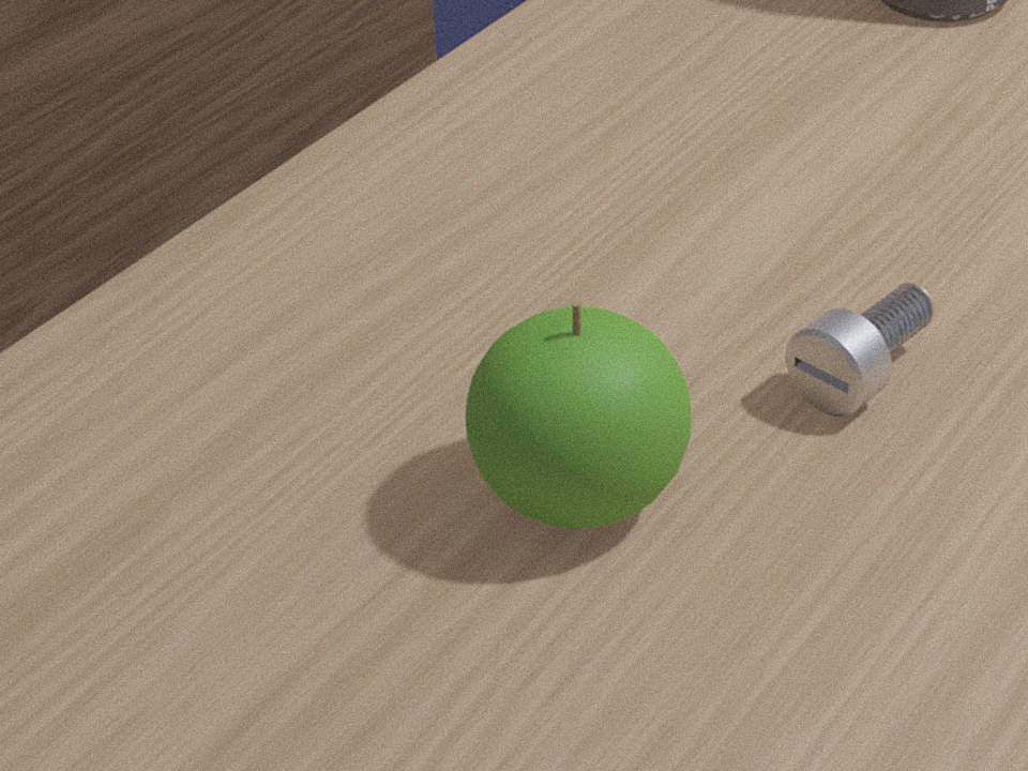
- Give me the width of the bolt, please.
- 2.7 cm
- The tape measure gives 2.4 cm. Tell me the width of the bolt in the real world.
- 2.4 cm
